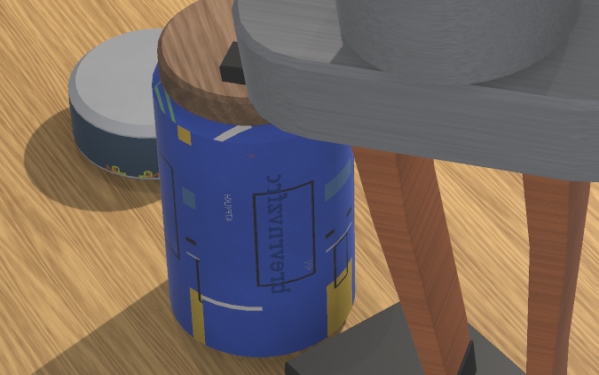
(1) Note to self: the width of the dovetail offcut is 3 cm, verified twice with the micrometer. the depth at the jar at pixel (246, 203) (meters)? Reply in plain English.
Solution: 0.956 metres from the camera.
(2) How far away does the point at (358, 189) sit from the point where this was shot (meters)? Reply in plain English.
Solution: Approximately 1.11 metres.
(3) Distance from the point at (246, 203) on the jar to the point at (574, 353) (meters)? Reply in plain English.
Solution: ~0.174 metres
